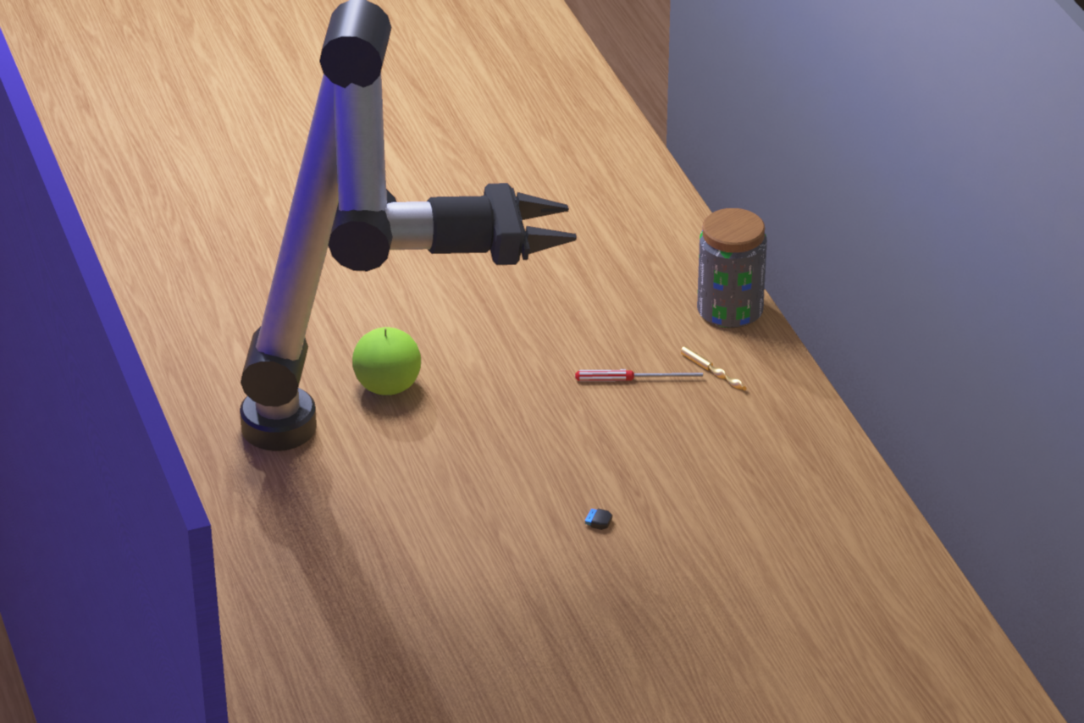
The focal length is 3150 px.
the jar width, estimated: 0.08 metres
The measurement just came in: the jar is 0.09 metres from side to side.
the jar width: 0.09 metres
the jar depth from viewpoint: 4.27 metres
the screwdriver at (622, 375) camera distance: 4.24 metres
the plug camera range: 4.01 metres
